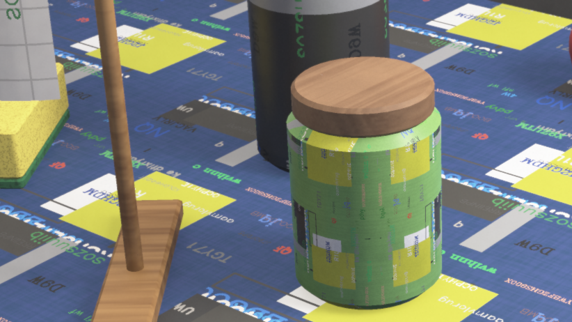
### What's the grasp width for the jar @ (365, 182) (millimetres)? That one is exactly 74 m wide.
It looks closer to 74 mm, so I'd double-check that 74 m.

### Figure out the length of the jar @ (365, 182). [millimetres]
Approximately 126 mm.

